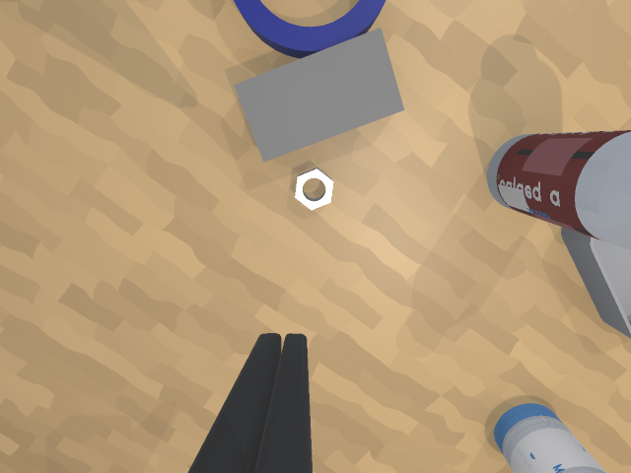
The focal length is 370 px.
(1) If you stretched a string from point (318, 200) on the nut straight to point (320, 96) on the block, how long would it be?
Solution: ~70 millimetres
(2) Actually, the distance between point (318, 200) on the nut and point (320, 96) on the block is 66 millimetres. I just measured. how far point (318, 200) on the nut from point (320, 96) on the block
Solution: 66 millimetres
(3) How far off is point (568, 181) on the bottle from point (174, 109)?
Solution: ~232 millimetres
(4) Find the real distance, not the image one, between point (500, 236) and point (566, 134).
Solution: ~87 millimetres
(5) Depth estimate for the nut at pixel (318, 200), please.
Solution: ~249 millimetres
